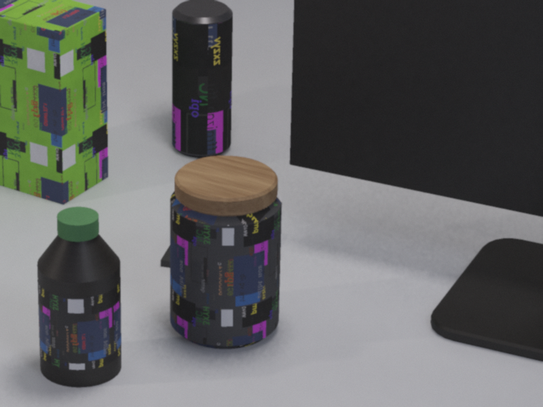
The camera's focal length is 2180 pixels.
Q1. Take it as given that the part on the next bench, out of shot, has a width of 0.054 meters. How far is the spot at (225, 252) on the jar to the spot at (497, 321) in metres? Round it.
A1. 0.2 meters.

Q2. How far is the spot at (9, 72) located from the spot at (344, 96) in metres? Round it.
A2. 0.3 meters.

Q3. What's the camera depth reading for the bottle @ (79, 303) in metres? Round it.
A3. 1.6 meters.

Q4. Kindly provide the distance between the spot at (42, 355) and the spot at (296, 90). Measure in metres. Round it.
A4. 0.3 meters.

